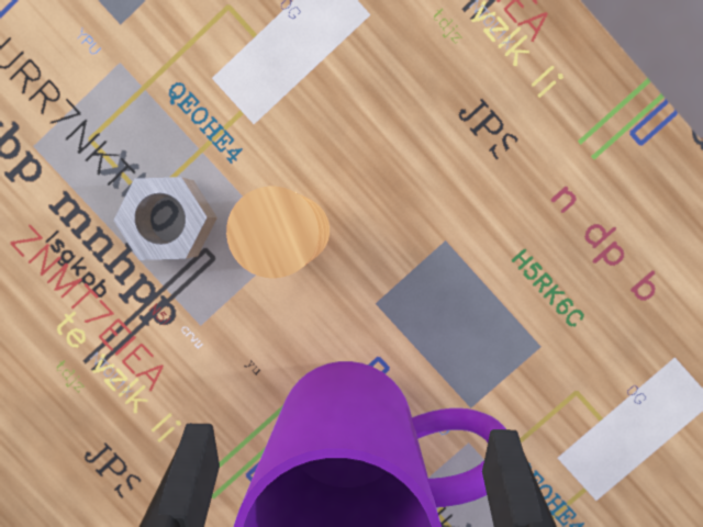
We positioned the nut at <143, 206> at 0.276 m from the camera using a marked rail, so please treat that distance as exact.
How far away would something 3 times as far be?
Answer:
Going by the figure you gave, it's 0.828 m.
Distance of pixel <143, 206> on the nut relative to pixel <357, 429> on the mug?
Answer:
It comes to 0.156 m.
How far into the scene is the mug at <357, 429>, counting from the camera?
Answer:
That's 0.197 m.
